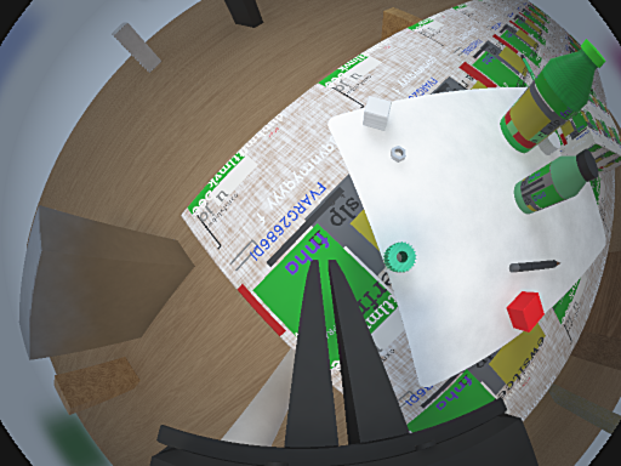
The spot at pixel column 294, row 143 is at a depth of 25.5 centimetres.
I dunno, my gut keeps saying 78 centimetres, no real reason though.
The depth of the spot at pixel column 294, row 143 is 25.5 centimetres.
